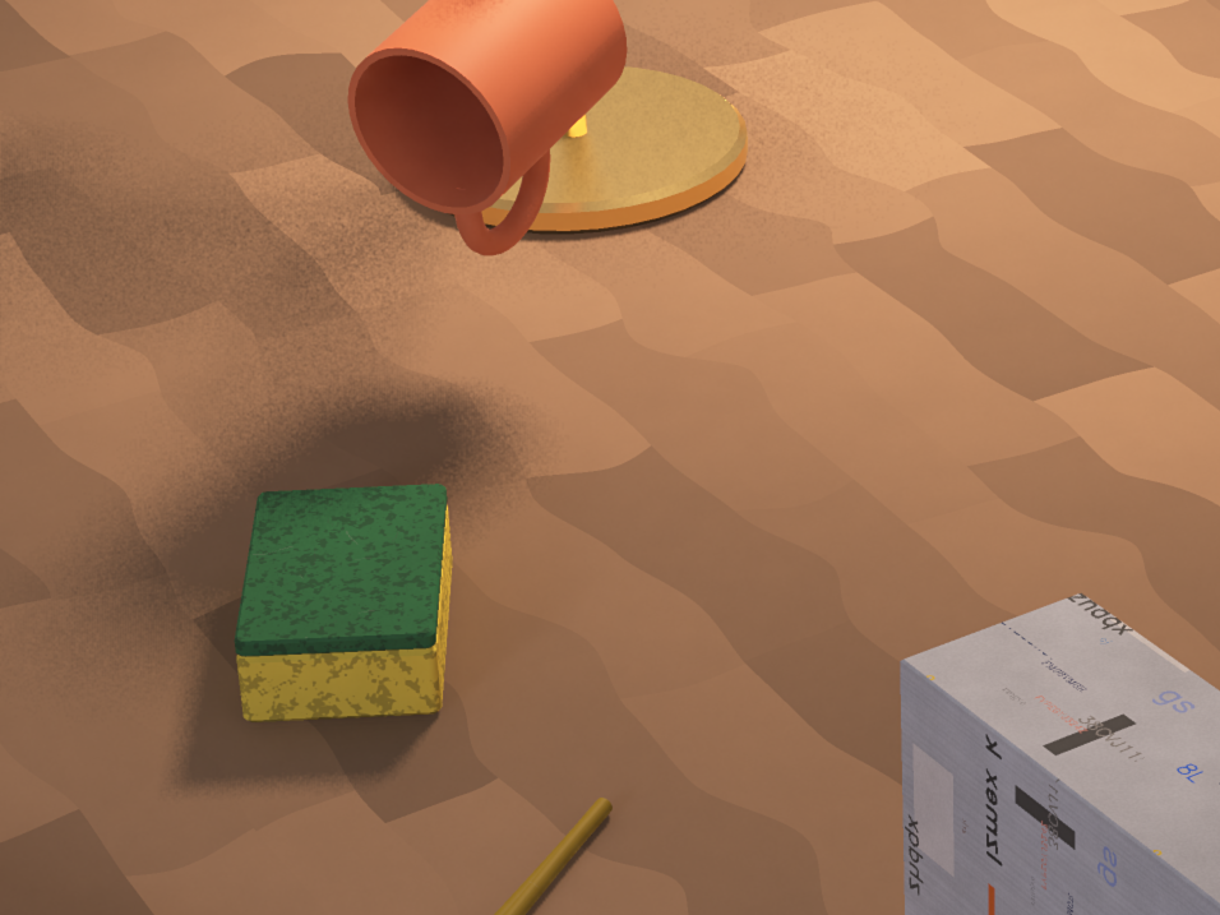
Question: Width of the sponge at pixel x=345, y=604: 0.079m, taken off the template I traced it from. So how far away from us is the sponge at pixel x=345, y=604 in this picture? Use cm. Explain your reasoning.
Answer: True size = 7.9 cm, as given
Endpoints: (239, 607), (450, 598)
Apparent size = sqrt((450 - 239)**2 + (607 - 598)**2) = 211 px
Focal length ~ 3920 px
Depth = focal length * true size / apparent size = 3920 * 7.9 / 211 = 146.8 cm
